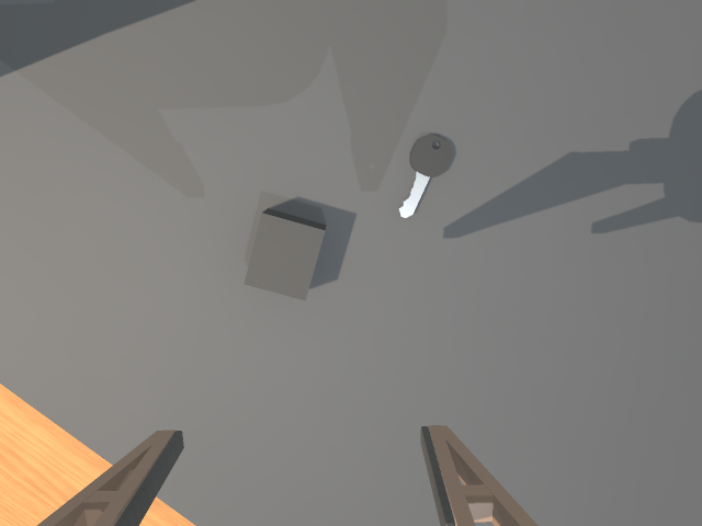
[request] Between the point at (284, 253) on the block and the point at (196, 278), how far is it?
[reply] 5.2 centimeters.
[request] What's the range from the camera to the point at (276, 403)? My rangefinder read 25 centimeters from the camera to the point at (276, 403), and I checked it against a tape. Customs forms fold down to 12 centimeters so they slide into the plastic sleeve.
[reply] 25 centimeters.
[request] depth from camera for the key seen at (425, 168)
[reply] 22.2 centimeters.
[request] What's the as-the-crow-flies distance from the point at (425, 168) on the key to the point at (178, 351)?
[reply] 15.5 centimeters.
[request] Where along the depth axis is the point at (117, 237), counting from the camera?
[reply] 22.8 centimeters.
